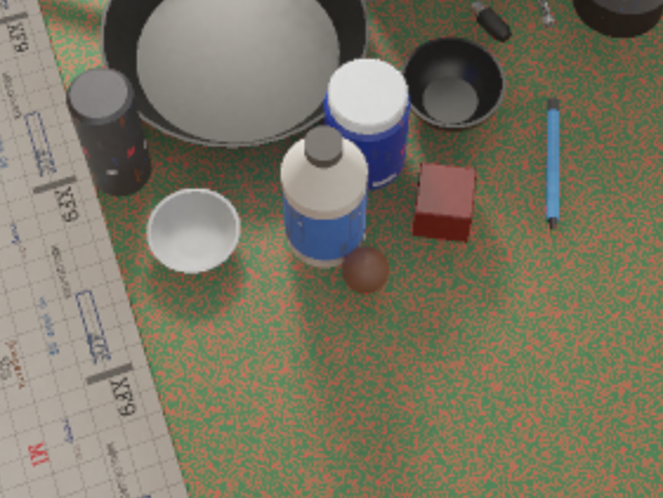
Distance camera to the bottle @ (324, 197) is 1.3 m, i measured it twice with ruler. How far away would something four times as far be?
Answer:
5.2 m
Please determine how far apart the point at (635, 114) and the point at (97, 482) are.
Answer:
1.389 m
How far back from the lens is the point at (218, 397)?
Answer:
1.374 m
